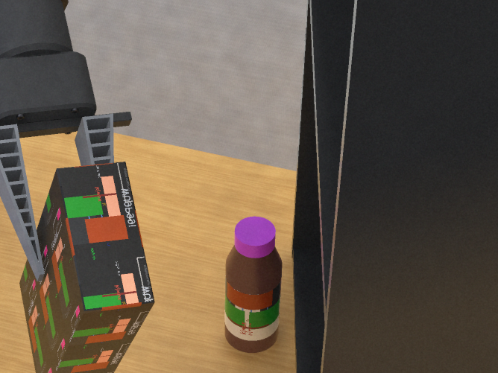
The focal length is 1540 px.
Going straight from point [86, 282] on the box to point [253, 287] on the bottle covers 326 millimeters.
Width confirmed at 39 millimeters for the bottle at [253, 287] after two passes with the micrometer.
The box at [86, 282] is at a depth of 779 millimeters.
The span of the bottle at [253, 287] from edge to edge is 39 millimeters.
